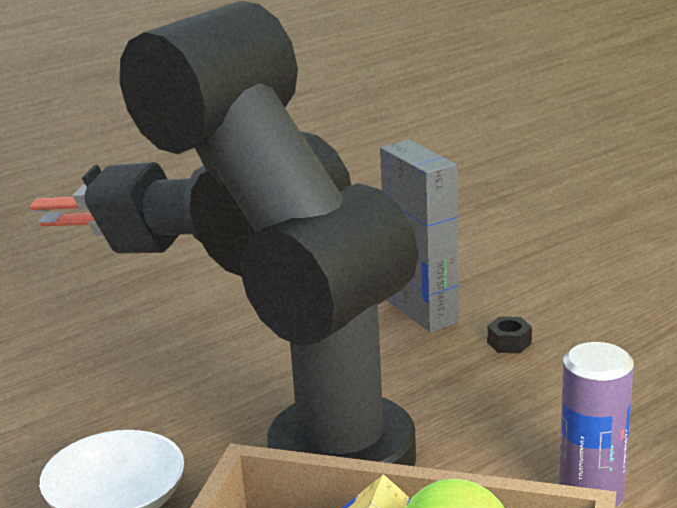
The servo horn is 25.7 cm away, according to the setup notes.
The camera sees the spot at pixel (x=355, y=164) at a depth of 167.4 cm.
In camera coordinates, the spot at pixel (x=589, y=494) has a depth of 87 cm.
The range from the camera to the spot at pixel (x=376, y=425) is 100.8 cm.
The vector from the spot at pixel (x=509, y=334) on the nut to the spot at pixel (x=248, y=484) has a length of 35.6 cm.
